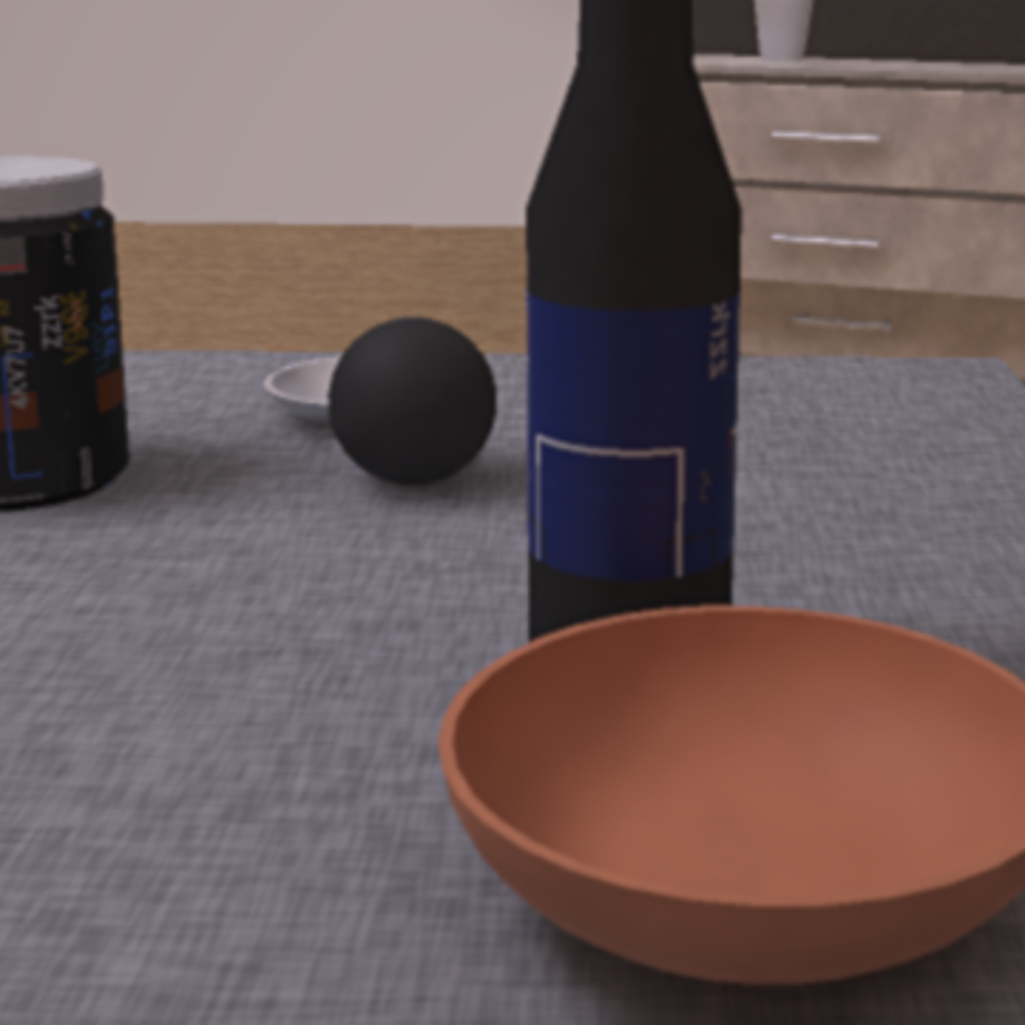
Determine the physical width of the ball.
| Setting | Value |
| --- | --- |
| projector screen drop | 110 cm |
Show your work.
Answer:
Depth ~ 62.6 cm
Edges: (327, 401), (495, 401)
Size in pixels = 495 - 327 = 168 px
Focal length ~ 1630 px
Physical size = depth * size in pixels / focal length = 62.6 * 168 / 1630 = 6.5 cm
